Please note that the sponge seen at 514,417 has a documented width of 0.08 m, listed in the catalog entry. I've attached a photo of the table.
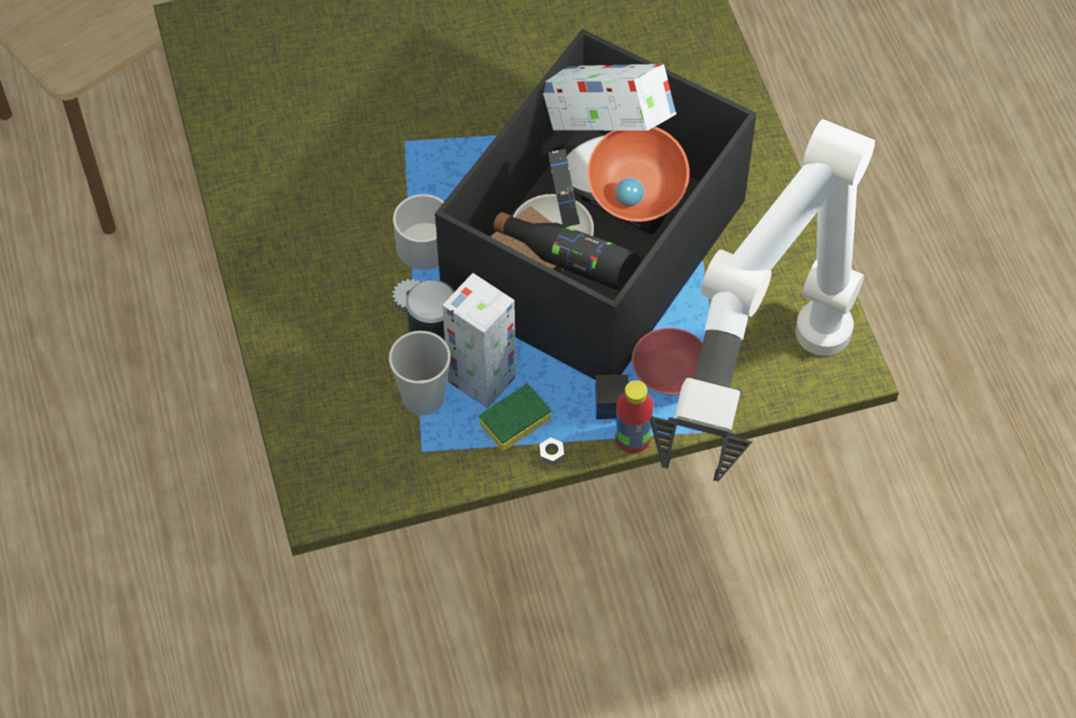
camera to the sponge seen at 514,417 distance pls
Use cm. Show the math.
True size ≈ 8.0 cm, as given
Opposite edges: (503, 399), (527, 435)
Size in the image = sqrt((527 - 503)^2 + (435 - 399)^2) = 43 px
Focal length ≈ 2140 px
Distance = focal length * true size / size in the image = 2140 * 8.0 / 43 = 398.1 cm
